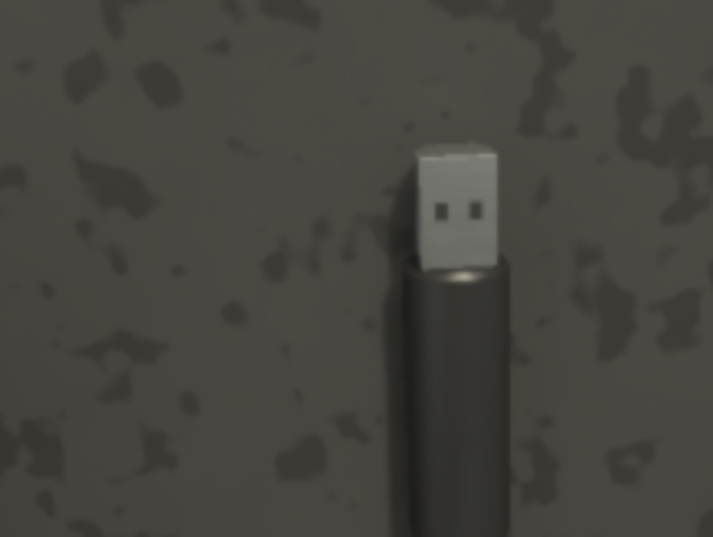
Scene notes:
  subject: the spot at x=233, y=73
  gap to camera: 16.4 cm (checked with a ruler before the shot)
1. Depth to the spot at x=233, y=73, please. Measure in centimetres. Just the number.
16.4
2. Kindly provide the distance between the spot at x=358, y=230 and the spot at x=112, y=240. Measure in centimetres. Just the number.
3.5
